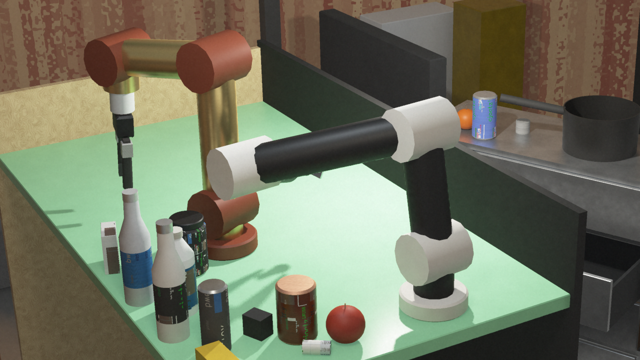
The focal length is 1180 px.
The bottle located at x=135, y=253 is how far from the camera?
2.24 meters
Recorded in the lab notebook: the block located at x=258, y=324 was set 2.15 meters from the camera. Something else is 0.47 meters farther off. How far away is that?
2.62 meters
